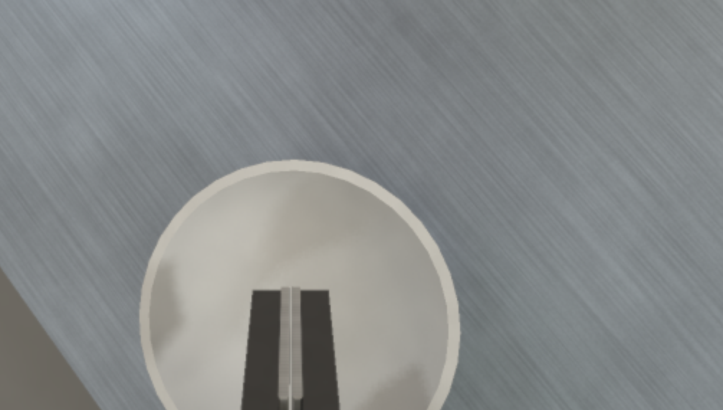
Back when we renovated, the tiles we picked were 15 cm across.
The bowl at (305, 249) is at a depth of 21 cm.
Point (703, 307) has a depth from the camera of 20.4 cm.
